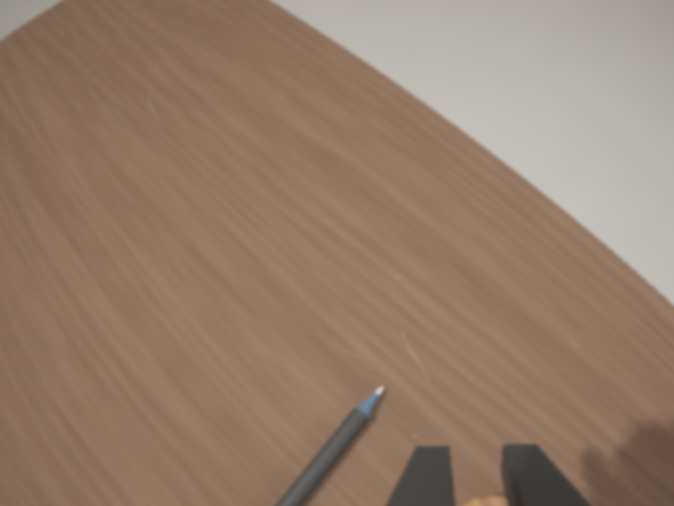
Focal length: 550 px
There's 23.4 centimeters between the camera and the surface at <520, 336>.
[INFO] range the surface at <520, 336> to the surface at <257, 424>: 12.2 centimeters
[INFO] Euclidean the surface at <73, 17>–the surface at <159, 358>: 29.2 centimeters
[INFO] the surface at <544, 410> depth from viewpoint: 21.6 centimeters
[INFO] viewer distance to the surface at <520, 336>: 23.4 centimeters
